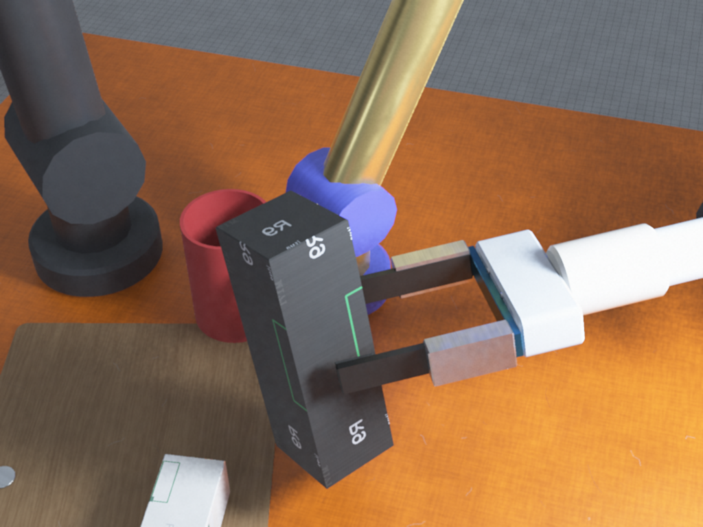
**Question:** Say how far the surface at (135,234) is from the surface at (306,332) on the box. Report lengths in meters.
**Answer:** 0.35 m.

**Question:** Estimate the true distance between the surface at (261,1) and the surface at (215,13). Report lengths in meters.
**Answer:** 0.127 m.

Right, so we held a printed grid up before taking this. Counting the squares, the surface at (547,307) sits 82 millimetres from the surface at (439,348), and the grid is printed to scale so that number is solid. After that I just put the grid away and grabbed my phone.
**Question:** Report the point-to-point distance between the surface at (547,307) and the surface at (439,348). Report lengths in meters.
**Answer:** 0.082 m.

